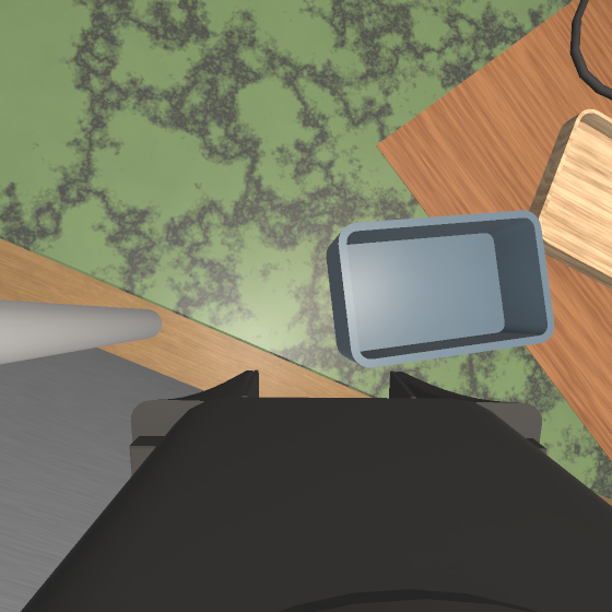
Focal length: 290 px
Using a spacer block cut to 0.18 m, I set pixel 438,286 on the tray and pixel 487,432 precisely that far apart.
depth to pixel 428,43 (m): 0.23
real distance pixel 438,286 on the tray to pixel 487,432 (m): 0.18
